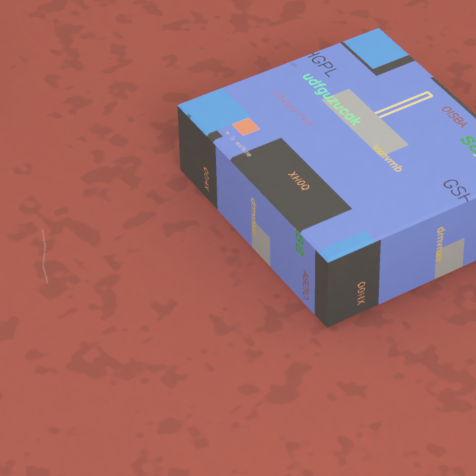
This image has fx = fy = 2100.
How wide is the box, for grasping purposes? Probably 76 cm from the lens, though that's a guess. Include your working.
Distance ≈ 63.8 cm
Endpoints: (232, 225), (475, 115)
Apparent span = √((475 − 232)² + (225 − 115)²) = 267 px
Physical span = distance × apparent span ÷ focal length = 63.8 × 267 ÷ 2100 = 8.1 cm
